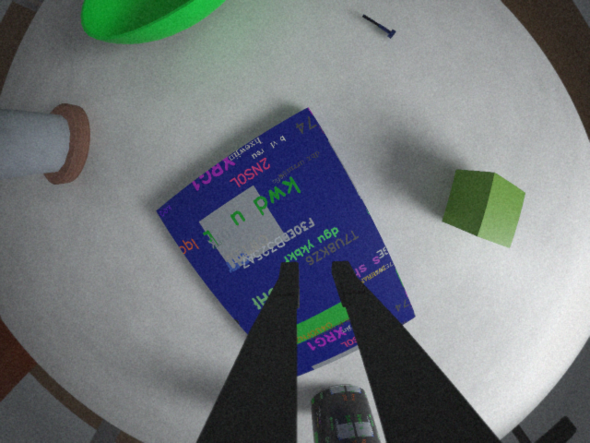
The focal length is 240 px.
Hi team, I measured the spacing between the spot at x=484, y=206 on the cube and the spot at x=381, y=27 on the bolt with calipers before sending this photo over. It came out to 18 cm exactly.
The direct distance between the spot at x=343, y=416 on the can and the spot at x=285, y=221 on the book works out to 22.4 cm.
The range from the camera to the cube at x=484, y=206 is 14.7 cm.
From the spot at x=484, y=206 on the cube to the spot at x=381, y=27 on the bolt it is 18 cm.
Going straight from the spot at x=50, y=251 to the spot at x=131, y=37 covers 30.1 cm.
